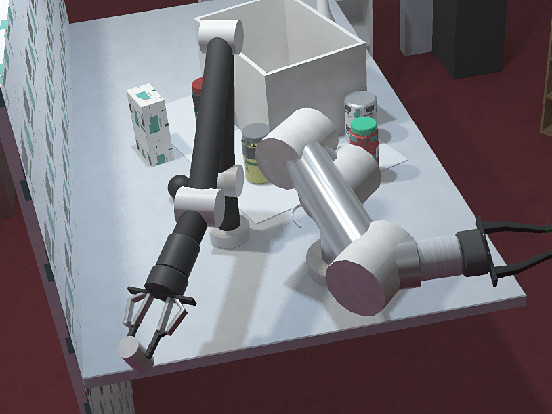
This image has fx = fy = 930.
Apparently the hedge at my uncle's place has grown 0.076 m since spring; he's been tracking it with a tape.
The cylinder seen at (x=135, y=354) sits 1.4 m from the camera.
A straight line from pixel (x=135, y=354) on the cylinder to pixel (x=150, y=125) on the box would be 0.8 m long.
